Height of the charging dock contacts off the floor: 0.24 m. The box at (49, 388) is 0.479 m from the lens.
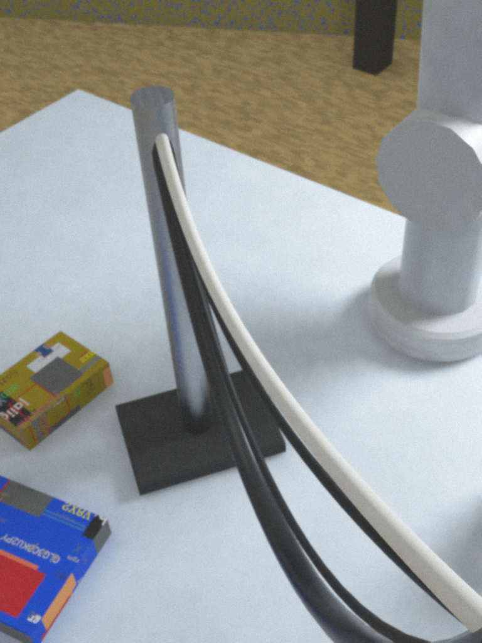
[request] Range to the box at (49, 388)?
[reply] 0.479 m
